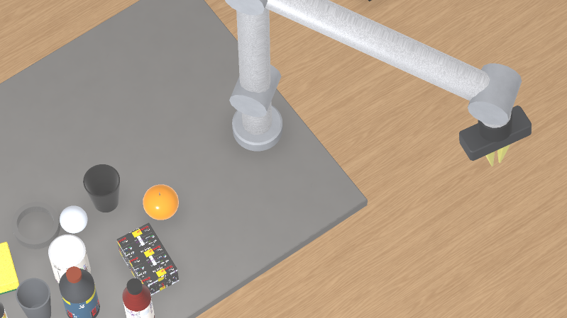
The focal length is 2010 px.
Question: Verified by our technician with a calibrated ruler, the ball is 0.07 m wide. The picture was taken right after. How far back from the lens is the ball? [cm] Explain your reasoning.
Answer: Actual size = 7.0 cm (as stated)
Edges: (59, 219), (86, 219)
Size in the image = 86 - 59 = 27 px
Depth = focal length * actual size / size in the image = 2010 * 7.0 / 27 = 521.1 cm
